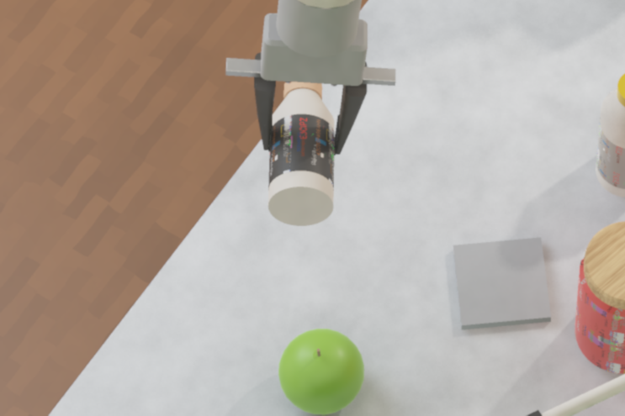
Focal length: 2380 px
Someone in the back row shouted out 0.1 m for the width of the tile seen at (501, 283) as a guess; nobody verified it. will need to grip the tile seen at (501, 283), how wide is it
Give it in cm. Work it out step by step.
Distance ≈ 199.3 cm
Opposite edges: (456, 287), (546, 279)
Size in the image = sqrt((546 - 456)^2 + (287 - 279)^2) = 90 px
Physical size = distance * size in the image / focal length = 199.3 * 90 / 2380 = 7.5 cm
